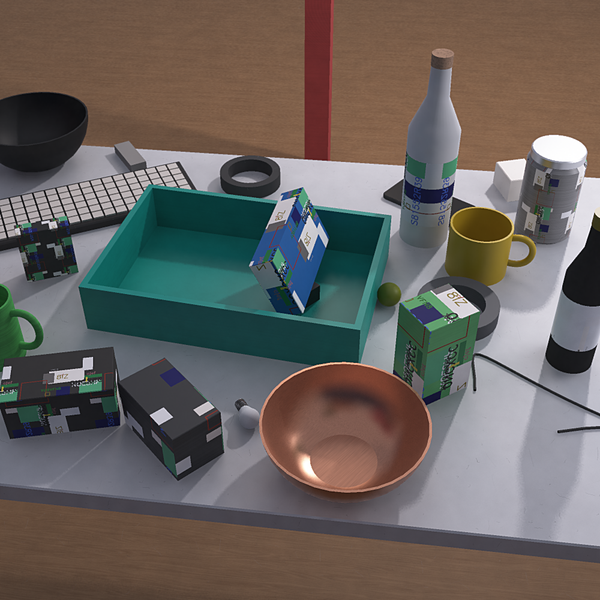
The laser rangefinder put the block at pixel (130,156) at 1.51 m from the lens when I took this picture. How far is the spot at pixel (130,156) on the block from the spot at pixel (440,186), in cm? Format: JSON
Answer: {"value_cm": 57.1}
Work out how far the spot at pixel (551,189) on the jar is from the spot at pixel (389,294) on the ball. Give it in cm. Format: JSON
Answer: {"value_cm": 29.8}
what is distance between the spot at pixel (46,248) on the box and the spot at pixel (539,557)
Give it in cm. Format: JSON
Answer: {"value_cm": 109.1}
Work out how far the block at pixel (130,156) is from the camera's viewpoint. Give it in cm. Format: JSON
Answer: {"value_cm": 151}
